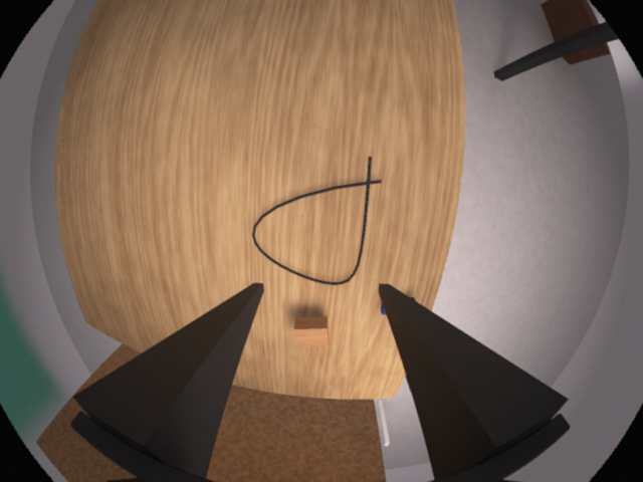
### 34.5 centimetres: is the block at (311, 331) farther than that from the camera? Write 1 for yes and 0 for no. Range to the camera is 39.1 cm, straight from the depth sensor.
1

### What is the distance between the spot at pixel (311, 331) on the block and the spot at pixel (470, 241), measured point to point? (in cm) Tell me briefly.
I get 179.7 centimetres.

